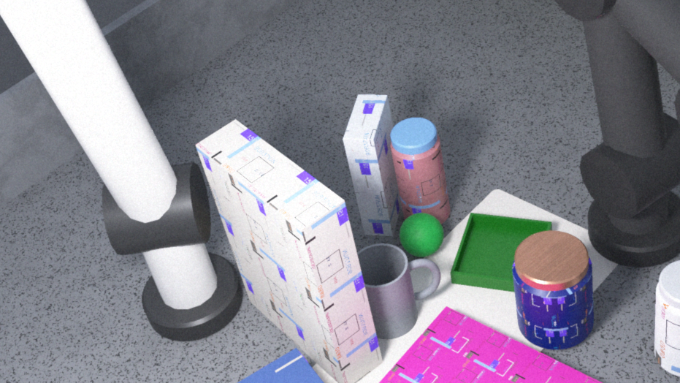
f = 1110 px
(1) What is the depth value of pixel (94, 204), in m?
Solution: 1.629
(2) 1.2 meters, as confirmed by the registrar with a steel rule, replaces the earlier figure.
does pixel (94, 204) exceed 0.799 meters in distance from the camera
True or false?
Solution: true
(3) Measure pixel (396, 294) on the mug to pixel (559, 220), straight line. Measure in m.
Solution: 0.202
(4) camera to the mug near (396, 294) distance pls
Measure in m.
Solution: 0.96
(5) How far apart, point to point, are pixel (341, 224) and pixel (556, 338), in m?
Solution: 0.225
